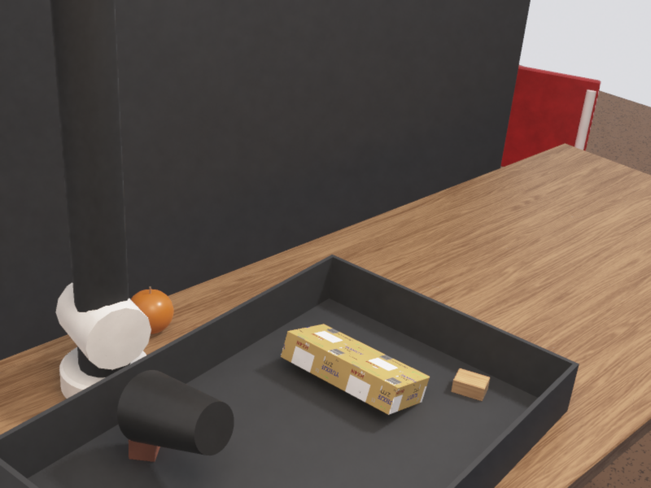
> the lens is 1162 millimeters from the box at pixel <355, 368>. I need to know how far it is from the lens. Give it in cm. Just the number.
116.2
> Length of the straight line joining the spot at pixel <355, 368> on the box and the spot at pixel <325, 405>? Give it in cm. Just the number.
6.7
